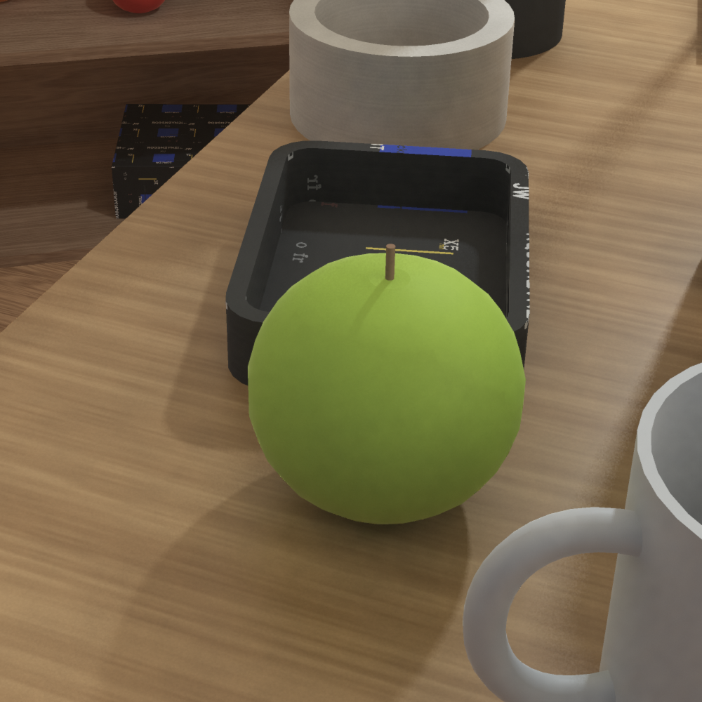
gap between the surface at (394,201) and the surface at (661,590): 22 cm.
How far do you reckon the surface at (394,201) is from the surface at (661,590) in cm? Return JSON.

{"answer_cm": 22}

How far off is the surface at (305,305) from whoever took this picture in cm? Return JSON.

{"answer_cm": 29.6}

